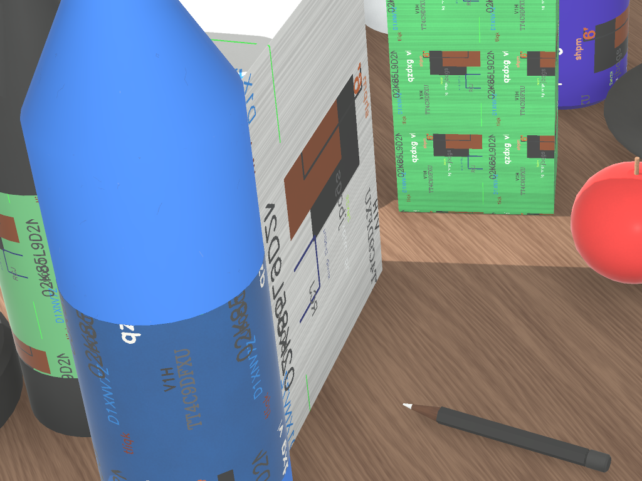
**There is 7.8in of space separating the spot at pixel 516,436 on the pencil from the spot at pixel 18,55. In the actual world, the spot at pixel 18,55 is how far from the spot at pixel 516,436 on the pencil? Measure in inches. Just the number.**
7.8

